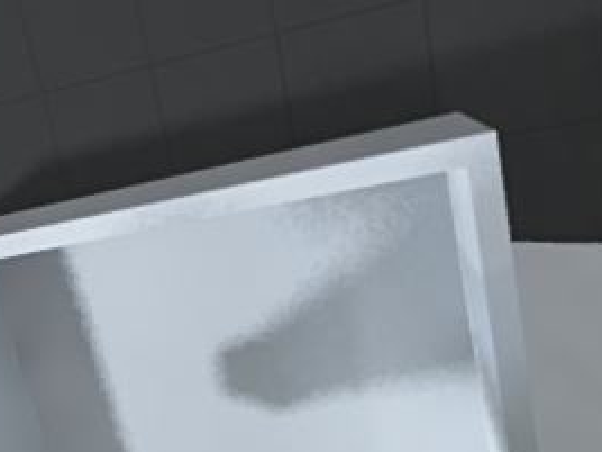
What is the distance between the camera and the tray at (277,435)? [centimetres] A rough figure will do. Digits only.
13
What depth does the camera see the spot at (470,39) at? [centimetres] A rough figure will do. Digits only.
11
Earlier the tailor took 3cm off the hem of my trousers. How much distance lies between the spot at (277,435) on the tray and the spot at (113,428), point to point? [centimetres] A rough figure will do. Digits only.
4
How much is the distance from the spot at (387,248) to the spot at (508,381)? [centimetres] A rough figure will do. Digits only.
4
